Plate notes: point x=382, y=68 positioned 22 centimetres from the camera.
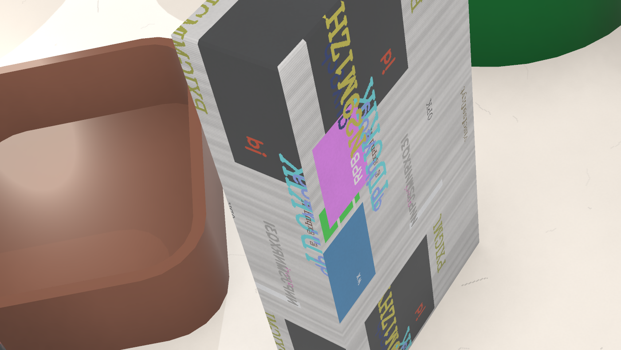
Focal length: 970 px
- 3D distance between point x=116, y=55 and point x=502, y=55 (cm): 15
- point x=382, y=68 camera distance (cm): 22
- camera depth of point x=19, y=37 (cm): 44
